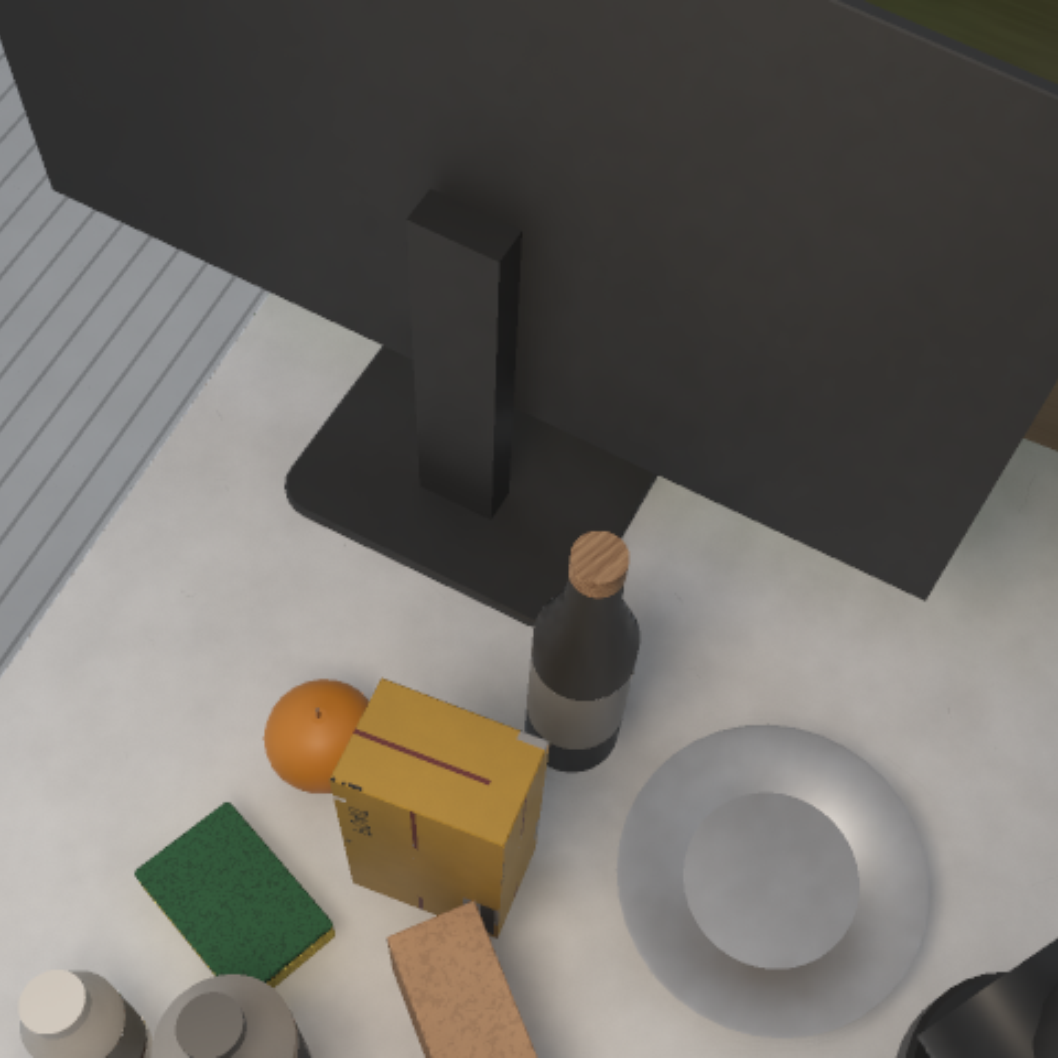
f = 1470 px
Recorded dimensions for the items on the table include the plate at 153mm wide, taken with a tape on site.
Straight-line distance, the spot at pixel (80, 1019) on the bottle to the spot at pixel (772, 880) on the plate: 315mm.
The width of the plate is 153mm.
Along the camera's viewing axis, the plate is 721mm out.
